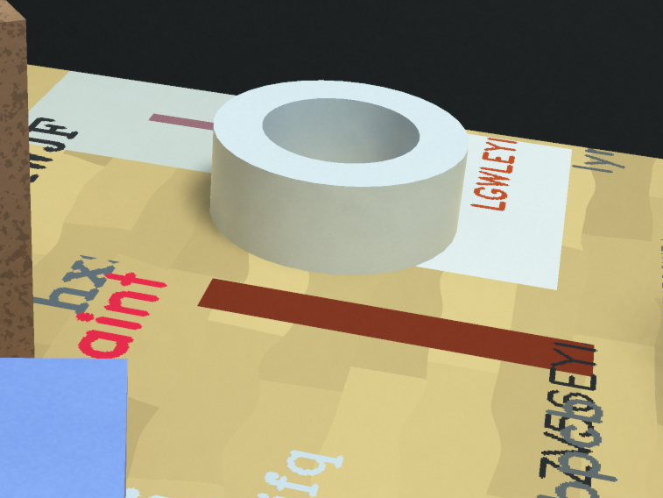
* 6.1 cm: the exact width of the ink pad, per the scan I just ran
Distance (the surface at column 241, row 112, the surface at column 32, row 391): 11.1 cm
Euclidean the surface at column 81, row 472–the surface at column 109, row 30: 42.4 cm
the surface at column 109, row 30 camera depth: 57.1 cm
